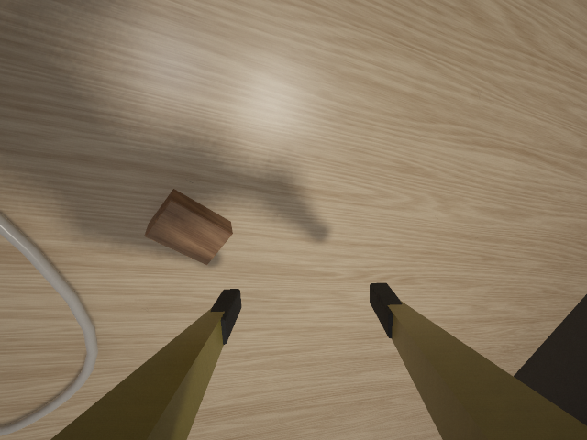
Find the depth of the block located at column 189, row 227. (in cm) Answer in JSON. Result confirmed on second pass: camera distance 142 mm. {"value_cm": 14.2}
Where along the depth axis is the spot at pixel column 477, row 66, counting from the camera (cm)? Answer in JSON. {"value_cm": 15.8}
